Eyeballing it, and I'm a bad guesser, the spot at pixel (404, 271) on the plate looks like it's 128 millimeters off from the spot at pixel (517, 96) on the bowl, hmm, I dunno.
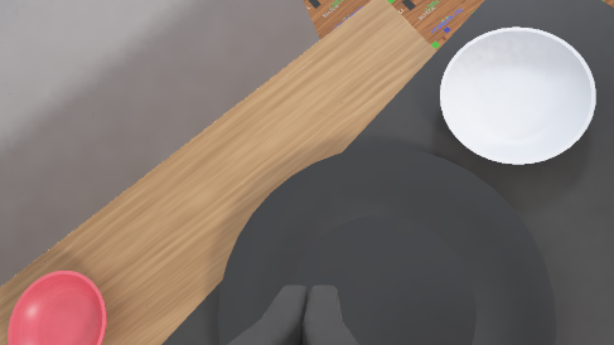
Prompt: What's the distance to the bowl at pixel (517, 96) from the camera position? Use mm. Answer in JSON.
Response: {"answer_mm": 416}

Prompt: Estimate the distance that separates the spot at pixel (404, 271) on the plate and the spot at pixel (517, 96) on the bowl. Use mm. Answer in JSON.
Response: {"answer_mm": 166}

